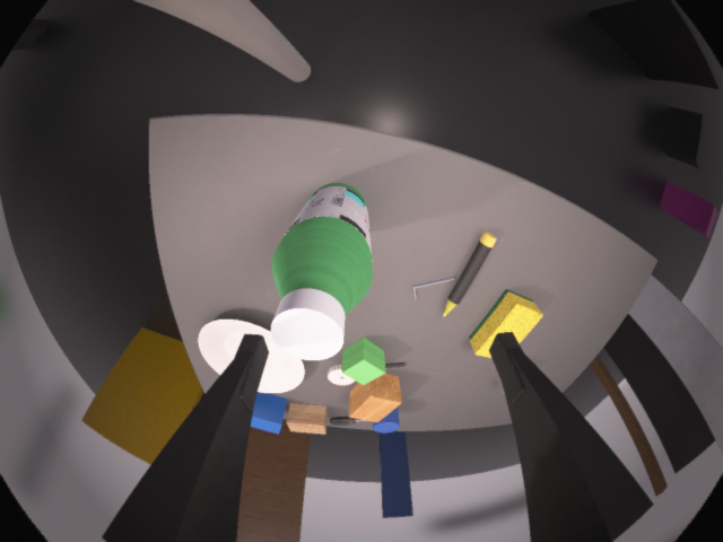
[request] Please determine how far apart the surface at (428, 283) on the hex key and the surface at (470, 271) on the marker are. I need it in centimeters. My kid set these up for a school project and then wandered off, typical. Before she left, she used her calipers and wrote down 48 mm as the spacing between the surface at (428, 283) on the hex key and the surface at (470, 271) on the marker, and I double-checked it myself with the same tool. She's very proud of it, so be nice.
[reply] 4.8 cm.
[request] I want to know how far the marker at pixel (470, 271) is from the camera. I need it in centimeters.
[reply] 25.4 cm.
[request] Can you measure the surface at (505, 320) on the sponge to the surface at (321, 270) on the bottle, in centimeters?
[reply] 24.9 cm.
